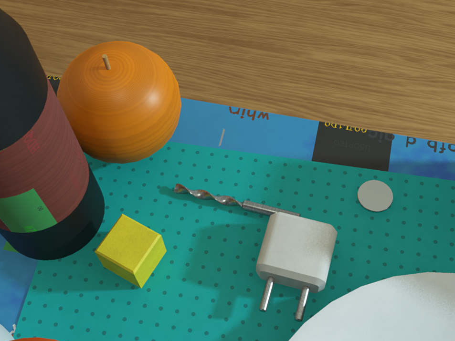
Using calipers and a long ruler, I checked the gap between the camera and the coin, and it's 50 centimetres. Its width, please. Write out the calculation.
Distance = 50.0 cm (given)
Edges: (358, 190), (392, 202)
Apparent span = √((392 − 358)² + (202 − 190)²) = 36 px
Focal length ≈ 630 px
True span = distance × apparent span / focal length = 50.0 × 36 / 630 = 2.9 cm
